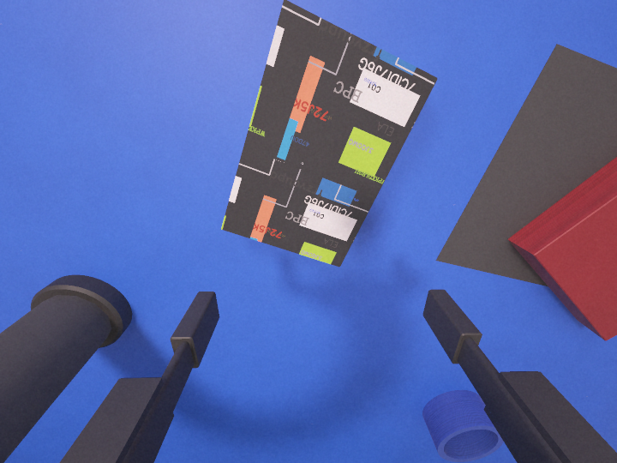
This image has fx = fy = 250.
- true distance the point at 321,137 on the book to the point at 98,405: 48cm
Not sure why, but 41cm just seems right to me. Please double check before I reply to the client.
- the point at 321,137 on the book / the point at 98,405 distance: 48cm
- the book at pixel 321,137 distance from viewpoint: 20cm
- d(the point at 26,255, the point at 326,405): 41cm
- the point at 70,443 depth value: 40cm
